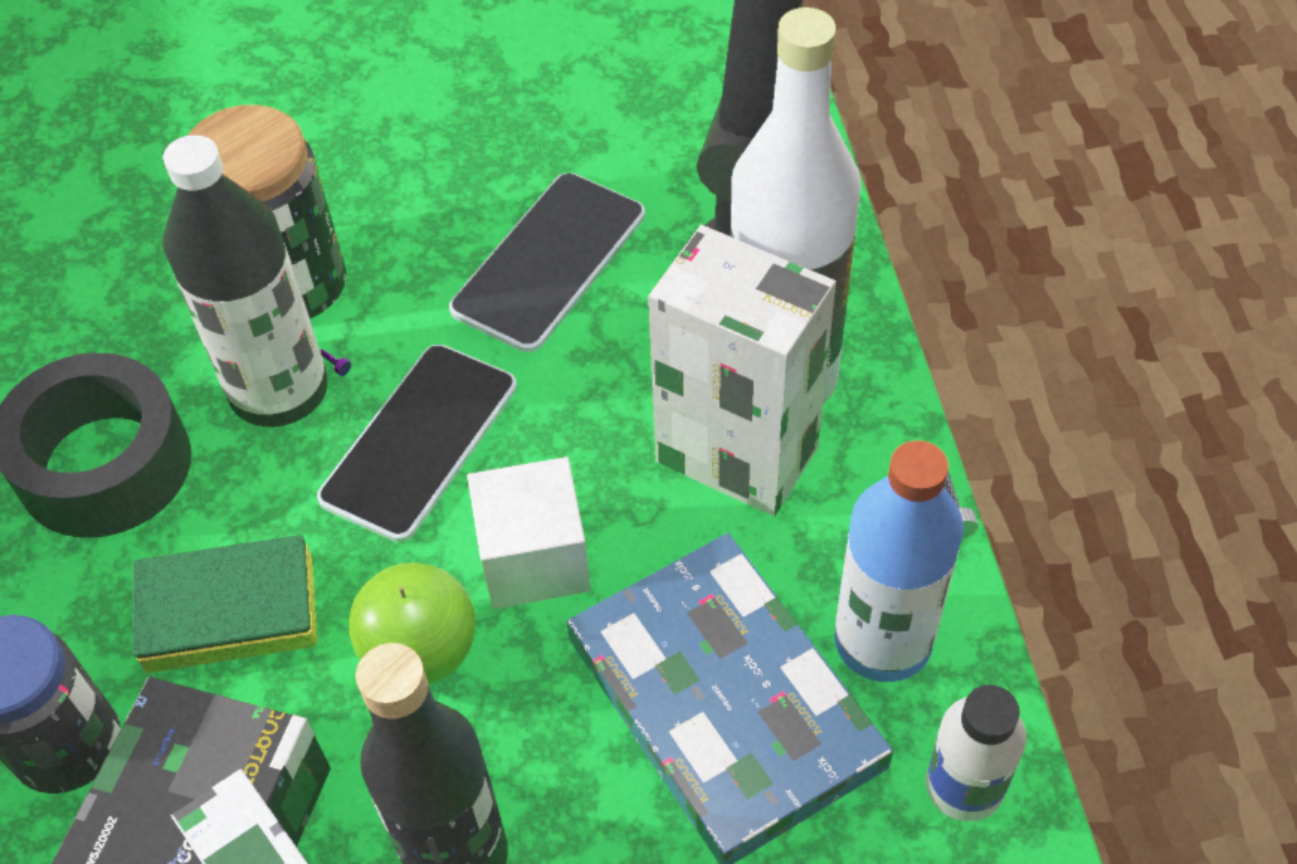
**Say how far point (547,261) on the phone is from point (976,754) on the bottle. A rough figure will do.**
0.49 metres

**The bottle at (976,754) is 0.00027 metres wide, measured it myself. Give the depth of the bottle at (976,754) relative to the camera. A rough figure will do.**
0.88 metres

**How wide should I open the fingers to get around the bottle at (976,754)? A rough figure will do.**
Roughly 0.05 metres. The 0.00027 metres figure must have the wrong number or unit.

